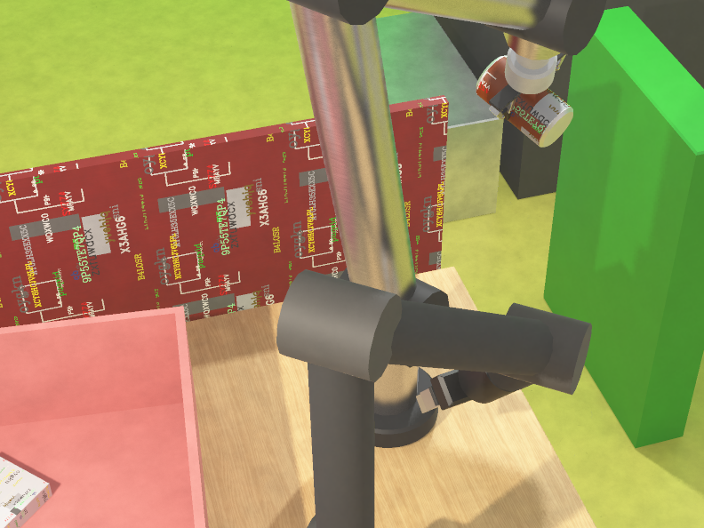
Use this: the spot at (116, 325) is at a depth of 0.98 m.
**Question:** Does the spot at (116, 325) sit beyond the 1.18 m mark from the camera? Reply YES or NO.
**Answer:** NO

